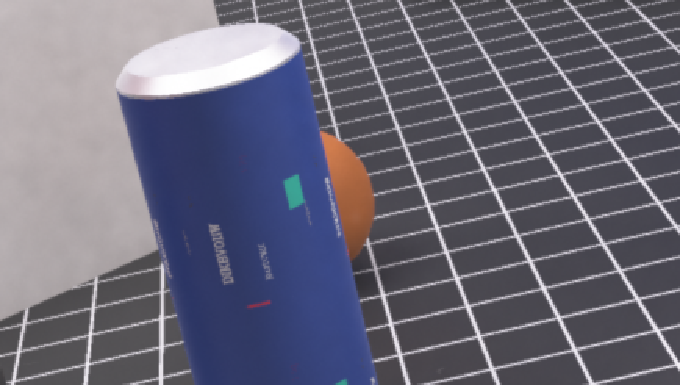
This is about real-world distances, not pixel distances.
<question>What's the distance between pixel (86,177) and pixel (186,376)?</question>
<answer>Straight line: 13.4 centimeters.</answer>
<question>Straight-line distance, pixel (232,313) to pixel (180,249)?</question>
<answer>Straight line: 2.3 centimeters.</answer>
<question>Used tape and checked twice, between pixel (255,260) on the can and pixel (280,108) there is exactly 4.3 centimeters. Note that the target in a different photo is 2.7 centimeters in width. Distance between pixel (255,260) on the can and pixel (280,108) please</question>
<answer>It comes to 4.3 centimeters.</answer>
